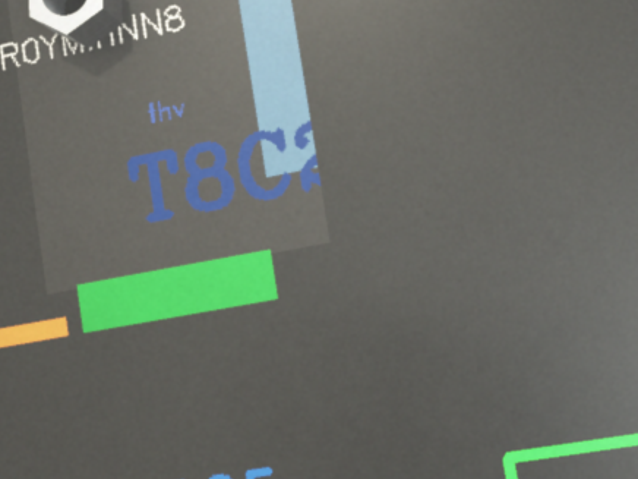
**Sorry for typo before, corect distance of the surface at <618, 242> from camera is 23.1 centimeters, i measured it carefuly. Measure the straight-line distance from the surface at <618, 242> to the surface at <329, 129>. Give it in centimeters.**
10.4 centimeters

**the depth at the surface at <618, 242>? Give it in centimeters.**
23.1 centimeters

